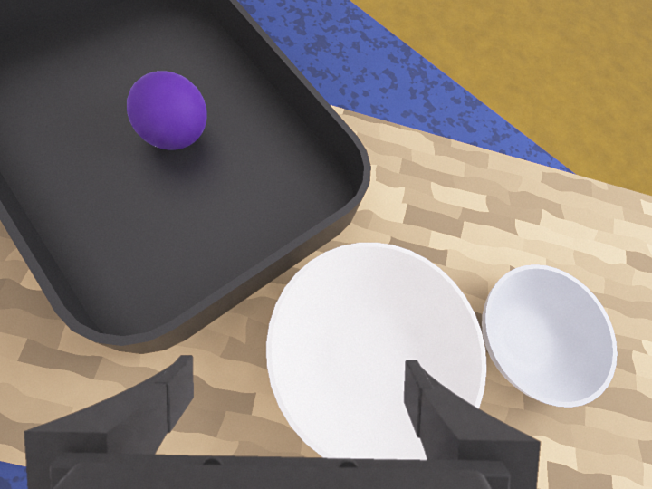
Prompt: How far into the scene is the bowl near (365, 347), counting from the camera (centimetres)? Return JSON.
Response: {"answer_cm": 28.8}

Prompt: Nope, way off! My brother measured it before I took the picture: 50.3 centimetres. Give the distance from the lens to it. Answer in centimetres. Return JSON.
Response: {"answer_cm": 50.3}

